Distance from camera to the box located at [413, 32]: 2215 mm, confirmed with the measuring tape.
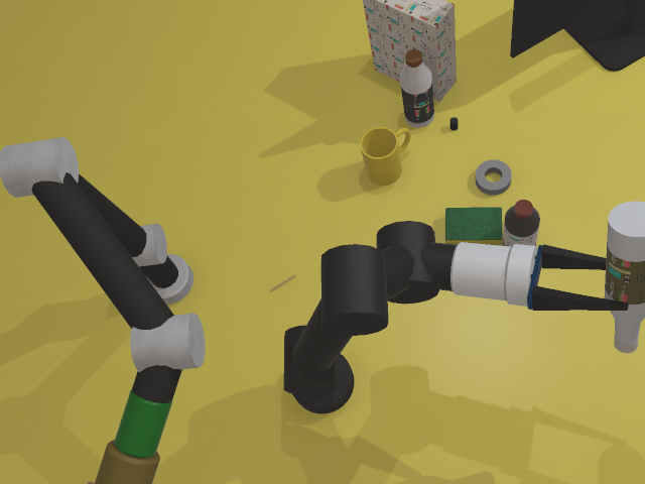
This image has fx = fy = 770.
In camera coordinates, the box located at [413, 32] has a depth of 2215 mm.
